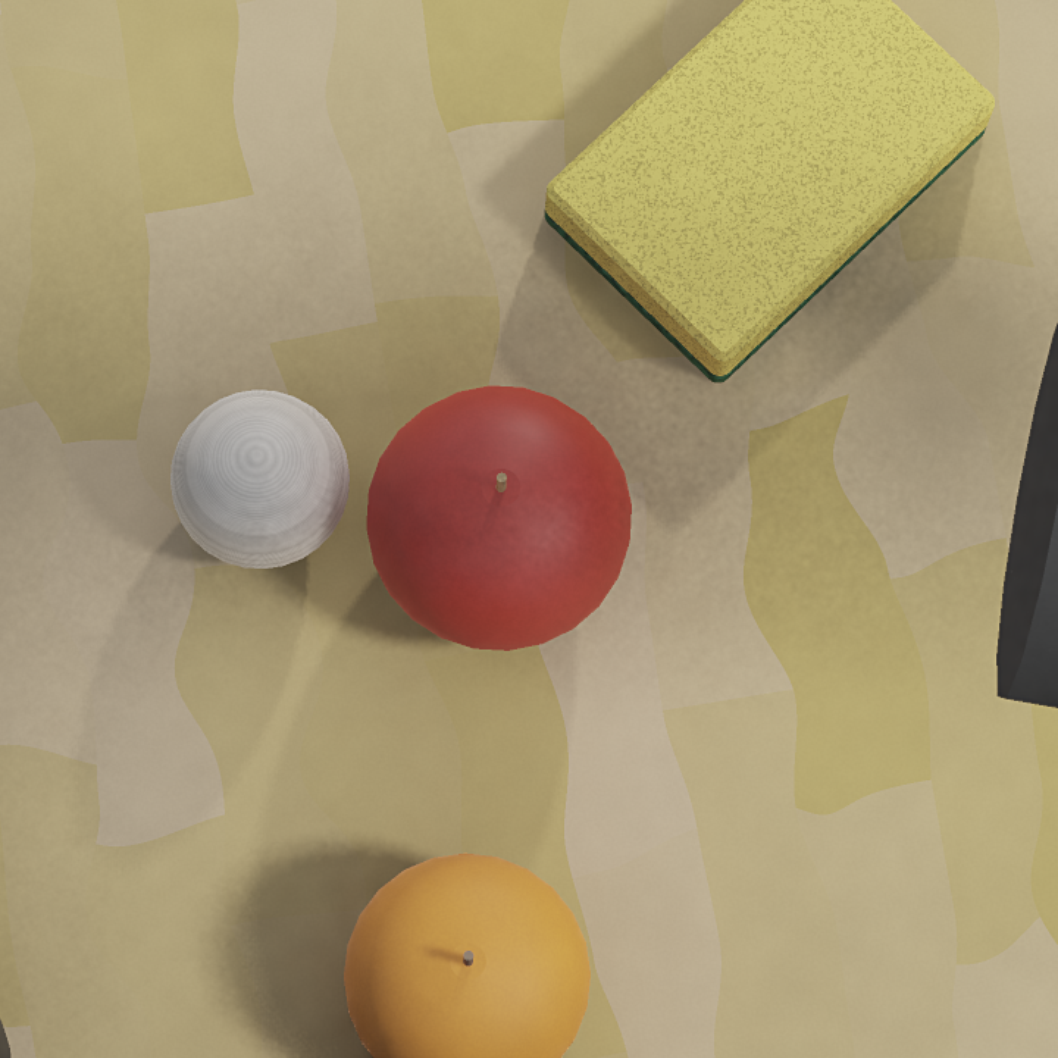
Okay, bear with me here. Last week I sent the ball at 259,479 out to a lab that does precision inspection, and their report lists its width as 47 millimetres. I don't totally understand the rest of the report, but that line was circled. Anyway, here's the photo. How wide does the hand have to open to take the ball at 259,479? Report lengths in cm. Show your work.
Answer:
True span = 4.7 cm (your figure)
There's nothing to calculate: the width is 4.7 cm.
